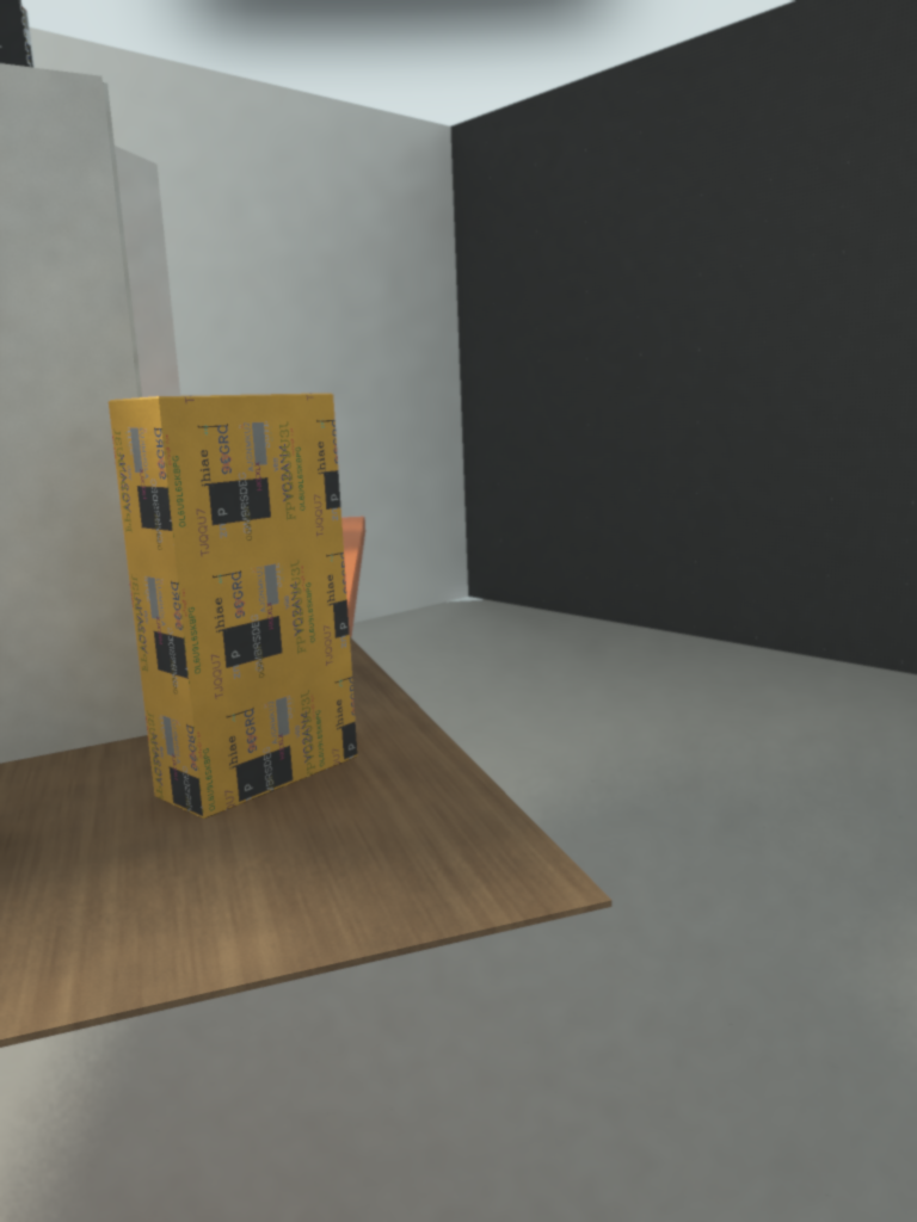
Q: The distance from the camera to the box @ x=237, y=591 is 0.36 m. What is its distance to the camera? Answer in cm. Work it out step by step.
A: Depth = 36.0 cm, as given
No estimate is needed, so the answer is 36.0 cm.
